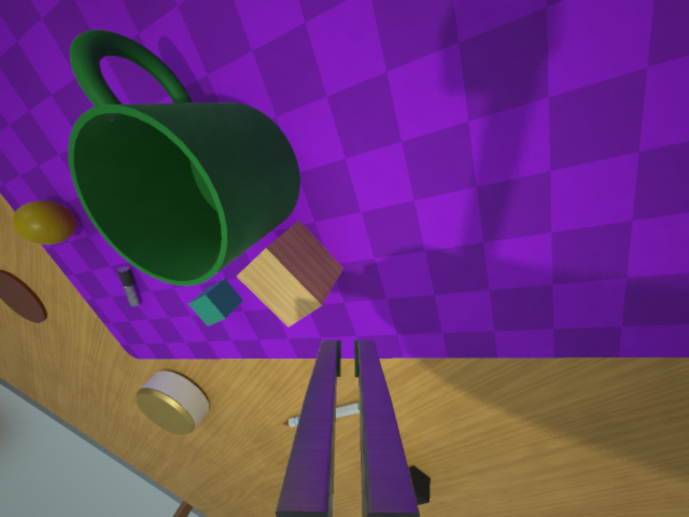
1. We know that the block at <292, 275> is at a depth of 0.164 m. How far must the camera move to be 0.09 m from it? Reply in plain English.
That would be 0.074 m.
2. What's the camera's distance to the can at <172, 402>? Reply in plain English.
It's 0.322 m away.
